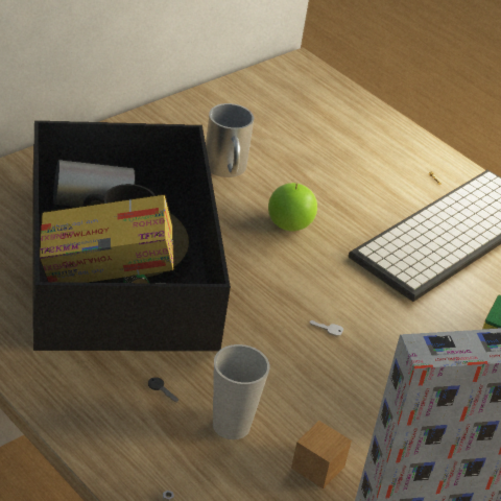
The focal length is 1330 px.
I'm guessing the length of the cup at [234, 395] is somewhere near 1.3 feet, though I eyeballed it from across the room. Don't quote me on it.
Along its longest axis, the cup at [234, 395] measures 0.4 feet.
